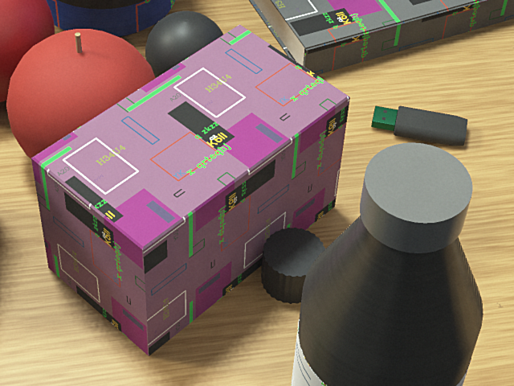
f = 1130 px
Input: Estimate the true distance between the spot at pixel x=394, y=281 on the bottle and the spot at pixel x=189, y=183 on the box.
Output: Somewhere around 0.151m.
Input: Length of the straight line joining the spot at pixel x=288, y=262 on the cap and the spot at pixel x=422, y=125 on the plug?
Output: approx 0.123m
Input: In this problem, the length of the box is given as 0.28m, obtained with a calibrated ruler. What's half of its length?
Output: That comes to 0.14m.
